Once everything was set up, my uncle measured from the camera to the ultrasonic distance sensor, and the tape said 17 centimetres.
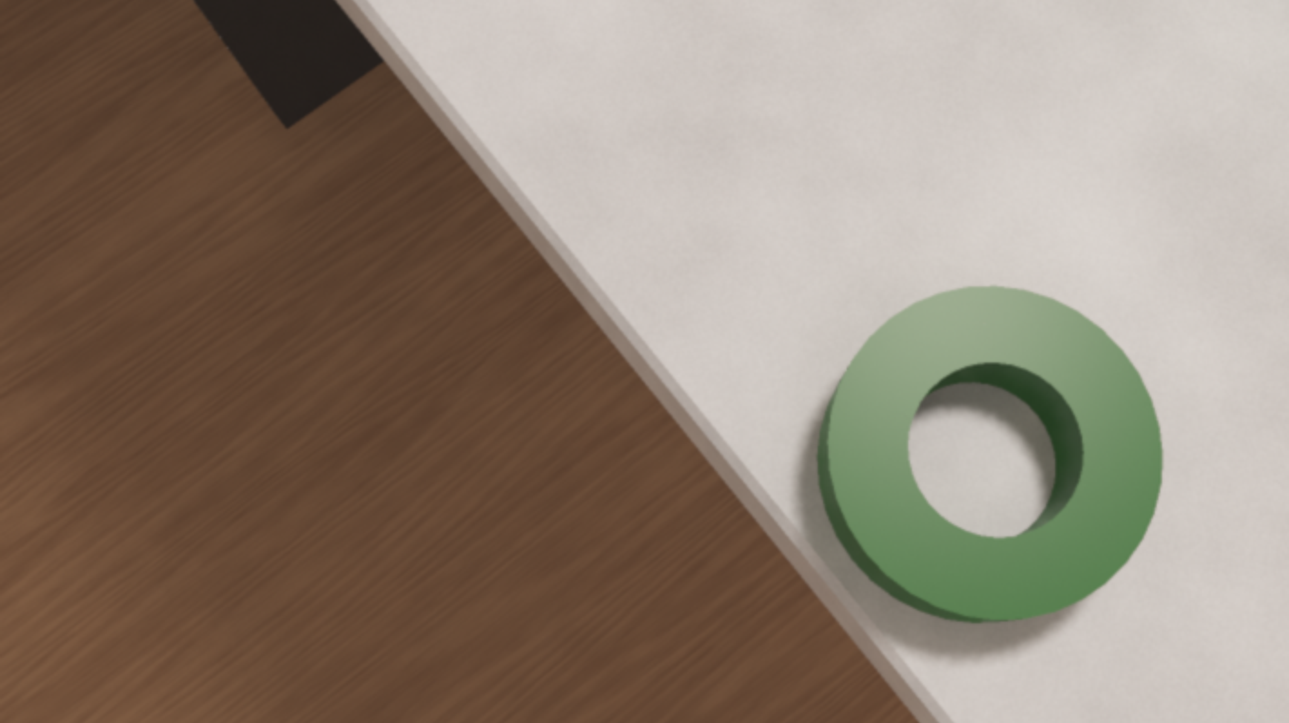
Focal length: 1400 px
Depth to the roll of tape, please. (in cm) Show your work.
Actual span ≈ 6.3 cm
Opposite edges: (818, 454), (1163, 454)
Span in pixels = 1163 - 818 = 345 px
Distance from the camera = focal length × actual span / span in pixels = 1400 × 6.3 / 345 = 25.6 cm
